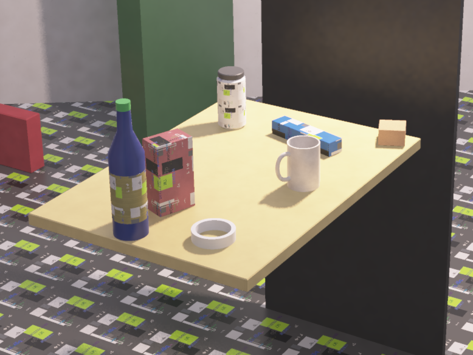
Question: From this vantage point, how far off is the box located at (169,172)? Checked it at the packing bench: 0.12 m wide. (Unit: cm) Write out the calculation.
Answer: Physical span = 12.0 cm (as stated)
Opposite edges: (146, 174), (193, 170)
Span in pixels = √((193 - 146)² + (174 - 170)²) = 47 px
Focal length ≈ 1250 px
Depth = focal length × physical span / span in pixels = 1250 × 12.0 / 47 = 319.1 cm
